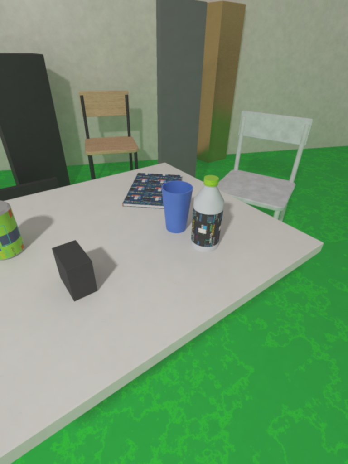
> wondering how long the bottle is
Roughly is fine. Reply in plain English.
The true length of the bottle, not its pixel size, is 17 centimetres.
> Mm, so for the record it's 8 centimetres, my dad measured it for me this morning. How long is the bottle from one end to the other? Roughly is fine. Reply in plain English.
The overall length of the bottle works out to 8 centimetres.
